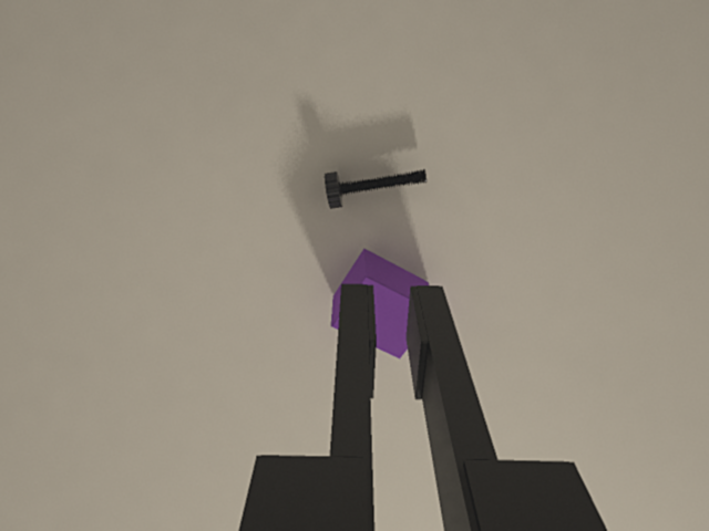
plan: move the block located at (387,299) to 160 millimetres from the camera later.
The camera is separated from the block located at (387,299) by 156 millimetres.
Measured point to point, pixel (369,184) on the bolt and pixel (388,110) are 24 millimetres apart.
